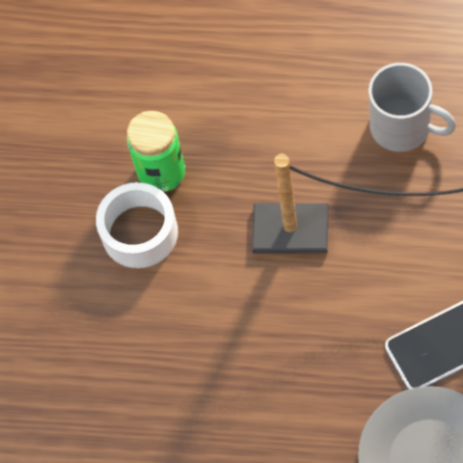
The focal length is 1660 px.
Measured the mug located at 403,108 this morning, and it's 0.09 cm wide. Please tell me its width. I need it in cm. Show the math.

0.09 cm can't be right, so I'll go by the picture.
Distance from the camera ≈ 210.3 cm
Endpoints: (370, 119), (431, 94)
Apparent size = √((431 − 370)² + (119 − 94)²) = 66 px
Real size = distance from the camera × apparent size / focal length = 210.3 × 66 / 1660 = 8.4 cm
